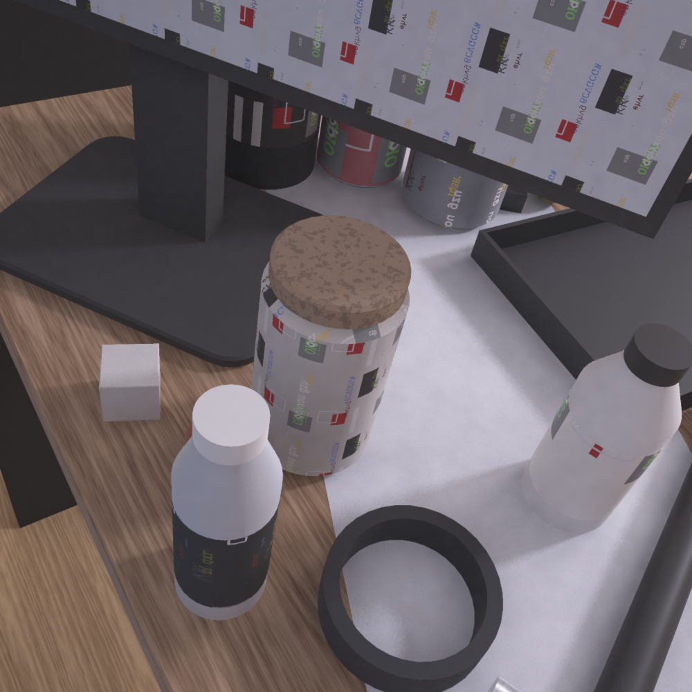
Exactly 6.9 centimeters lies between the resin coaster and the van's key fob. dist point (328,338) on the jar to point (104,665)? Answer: approximately 102 centimeters
